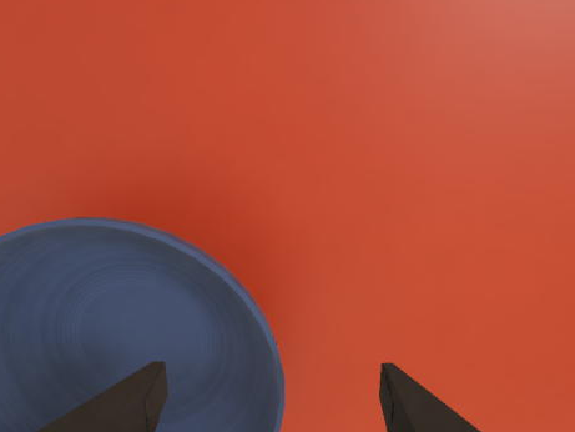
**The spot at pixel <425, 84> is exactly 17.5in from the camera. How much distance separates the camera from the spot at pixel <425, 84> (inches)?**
The camera sees the spot at pixel <425, 84> at a depth of 17.5in.

